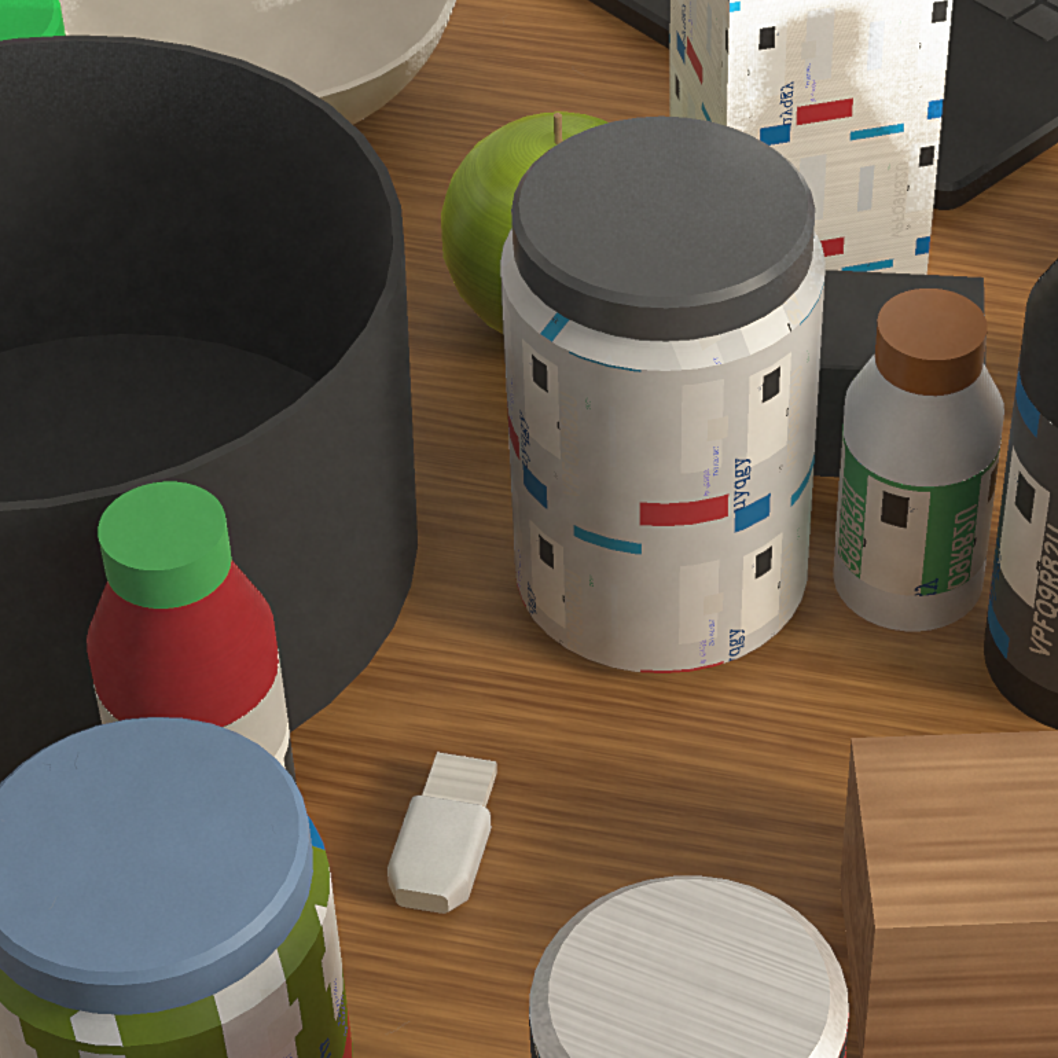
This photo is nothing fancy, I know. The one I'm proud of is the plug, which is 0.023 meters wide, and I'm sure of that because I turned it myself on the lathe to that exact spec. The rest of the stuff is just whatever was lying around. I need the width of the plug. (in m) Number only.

0.023

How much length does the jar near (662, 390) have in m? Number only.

0.158

